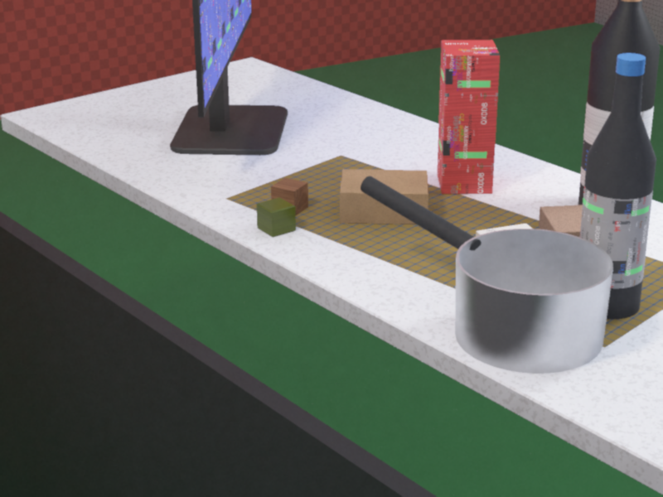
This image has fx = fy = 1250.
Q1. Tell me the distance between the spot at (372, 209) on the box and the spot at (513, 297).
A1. about 1.4 ft

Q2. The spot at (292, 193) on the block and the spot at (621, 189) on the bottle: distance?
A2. about 1.6 ft

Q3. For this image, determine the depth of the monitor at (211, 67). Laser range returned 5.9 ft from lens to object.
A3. 5.9 ft

